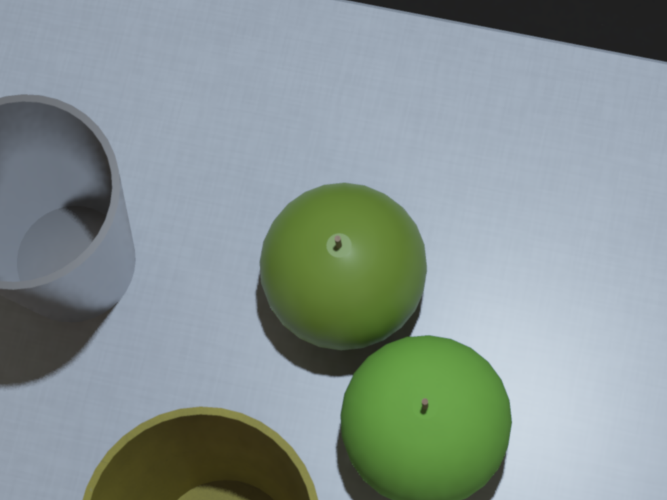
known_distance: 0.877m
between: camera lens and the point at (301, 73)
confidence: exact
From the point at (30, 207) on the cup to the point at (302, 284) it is 0.154m.
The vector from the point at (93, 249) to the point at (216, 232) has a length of 0.129m.
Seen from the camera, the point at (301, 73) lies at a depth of 0.877m.
